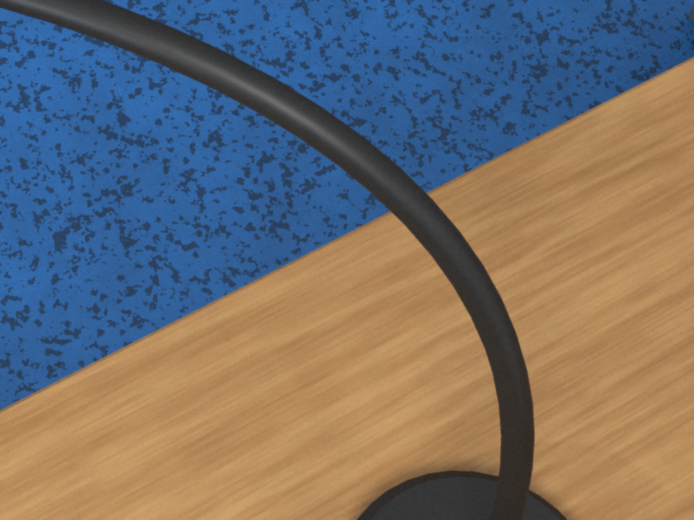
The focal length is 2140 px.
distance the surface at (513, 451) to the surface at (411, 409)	17.1 cm.
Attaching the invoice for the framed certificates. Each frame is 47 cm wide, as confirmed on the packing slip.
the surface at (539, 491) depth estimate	89.7 cm.
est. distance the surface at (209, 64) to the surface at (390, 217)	32.6 cm.
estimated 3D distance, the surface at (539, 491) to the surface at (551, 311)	8.8 cm.
